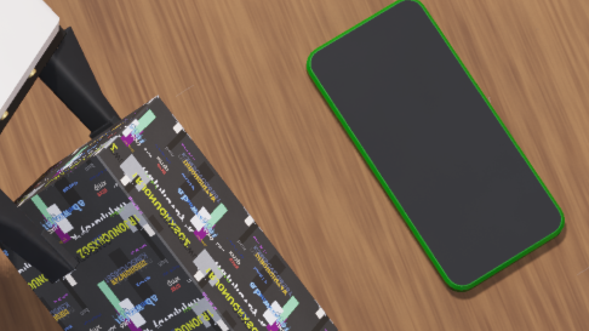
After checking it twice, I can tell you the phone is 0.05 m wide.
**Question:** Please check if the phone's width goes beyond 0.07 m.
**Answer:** no

